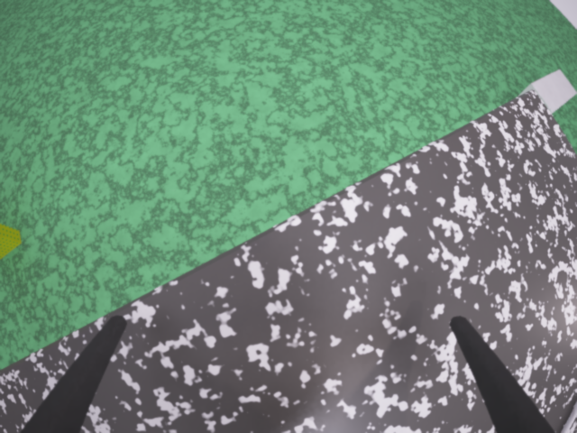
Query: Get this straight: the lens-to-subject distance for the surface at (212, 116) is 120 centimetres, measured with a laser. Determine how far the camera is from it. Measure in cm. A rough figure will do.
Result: That's 120 centimetres.
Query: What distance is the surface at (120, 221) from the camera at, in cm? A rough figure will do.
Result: That's 106 centimetres.
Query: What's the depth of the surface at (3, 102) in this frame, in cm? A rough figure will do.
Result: The camera is 121 centimetres from the surface at (3, 102).
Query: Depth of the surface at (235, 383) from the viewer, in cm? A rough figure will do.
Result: 10 centimetres.
